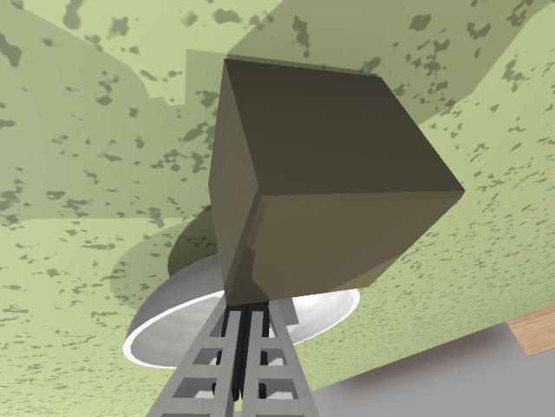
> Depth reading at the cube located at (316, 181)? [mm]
about 61 millimeters
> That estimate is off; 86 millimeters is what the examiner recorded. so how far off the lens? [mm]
86 millimeters
